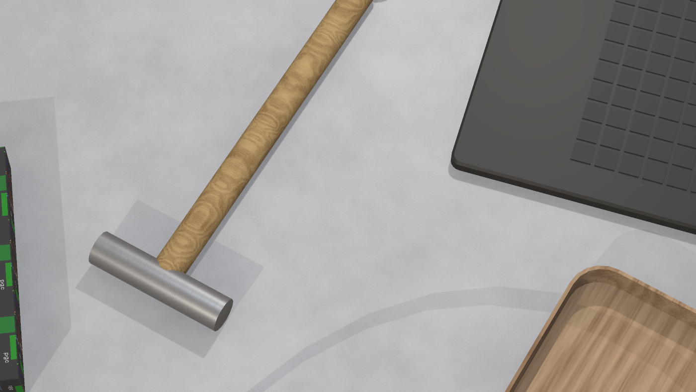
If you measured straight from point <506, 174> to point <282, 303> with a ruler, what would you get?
0.7 ft
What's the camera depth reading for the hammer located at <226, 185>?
5 ft
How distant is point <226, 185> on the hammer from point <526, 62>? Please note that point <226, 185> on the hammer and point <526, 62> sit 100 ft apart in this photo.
I think there's been a mix-up: it looks like 0.9 ft, not 100 ft.
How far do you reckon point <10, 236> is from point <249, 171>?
0.6 ft
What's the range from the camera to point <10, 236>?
4.9 ft
